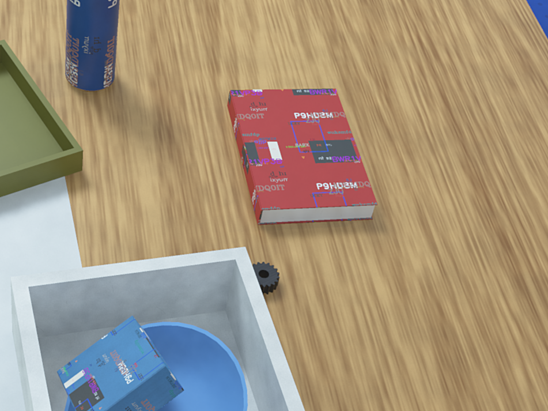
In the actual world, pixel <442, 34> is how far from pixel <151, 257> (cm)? 52.4cm
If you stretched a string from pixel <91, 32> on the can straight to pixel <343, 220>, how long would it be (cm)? 31.9cm
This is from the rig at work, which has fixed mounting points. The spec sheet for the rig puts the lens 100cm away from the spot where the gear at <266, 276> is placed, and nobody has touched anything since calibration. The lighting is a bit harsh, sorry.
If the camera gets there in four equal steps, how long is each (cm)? 25cm
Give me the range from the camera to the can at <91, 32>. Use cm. 108.1cm
